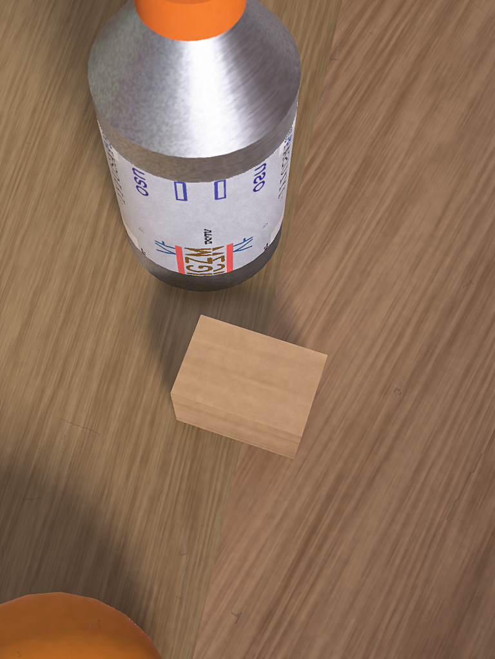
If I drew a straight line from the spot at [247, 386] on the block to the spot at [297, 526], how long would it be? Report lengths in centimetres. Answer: Around 5.7 centimeters
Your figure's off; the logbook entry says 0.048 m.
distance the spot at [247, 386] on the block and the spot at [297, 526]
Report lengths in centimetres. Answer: 4.8 centimeters
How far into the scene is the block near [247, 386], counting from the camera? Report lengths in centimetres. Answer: Around 22.5 centimeters
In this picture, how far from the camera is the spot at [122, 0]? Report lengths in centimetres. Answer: Around 31.1 centimeters
